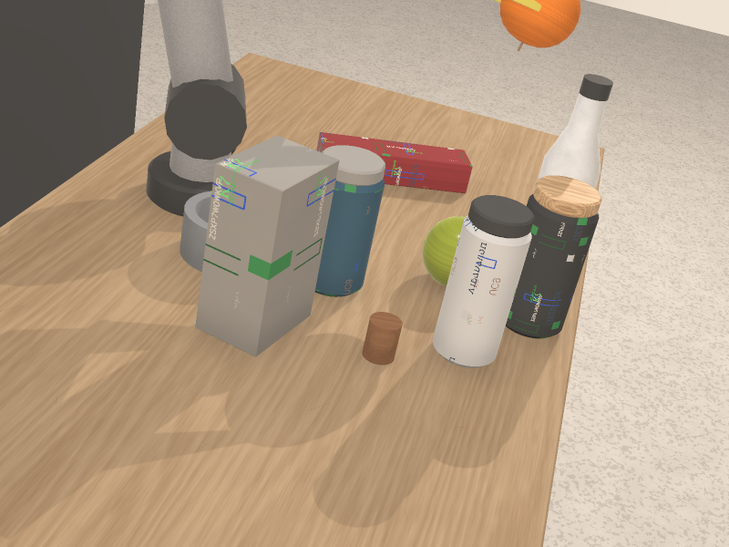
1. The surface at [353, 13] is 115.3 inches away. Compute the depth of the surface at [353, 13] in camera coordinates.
115.3 inches
